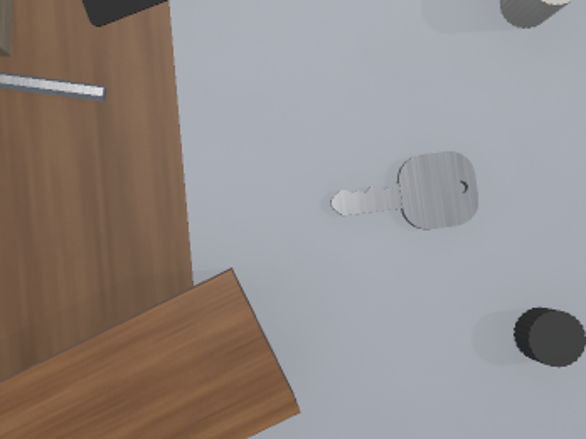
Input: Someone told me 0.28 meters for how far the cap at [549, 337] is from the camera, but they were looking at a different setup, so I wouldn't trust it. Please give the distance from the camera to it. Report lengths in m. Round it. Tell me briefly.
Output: 0.21 meters or so.
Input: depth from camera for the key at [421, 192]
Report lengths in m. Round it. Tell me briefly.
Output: Estimated at 0.22 meters.
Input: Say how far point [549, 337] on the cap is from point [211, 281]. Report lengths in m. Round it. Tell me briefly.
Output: 0.1 meters
